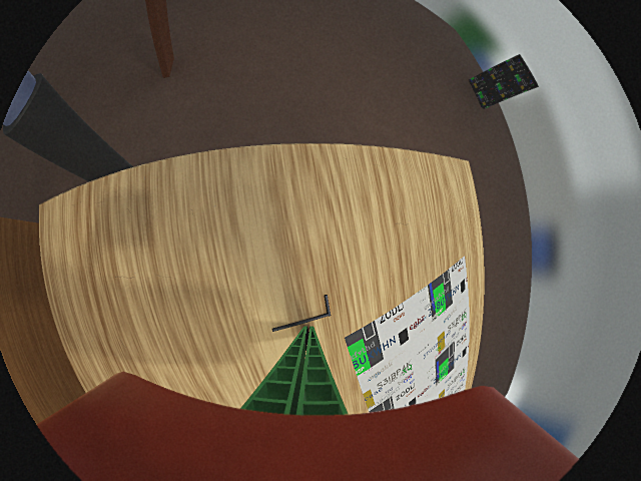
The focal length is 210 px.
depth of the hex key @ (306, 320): 15.9 cm
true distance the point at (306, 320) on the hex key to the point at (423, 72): 228.3 cm
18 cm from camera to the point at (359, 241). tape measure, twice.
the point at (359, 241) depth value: 18 cm
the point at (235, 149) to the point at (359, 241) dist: 12.6 cm
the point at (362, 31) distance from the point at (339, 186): 197.9 cm
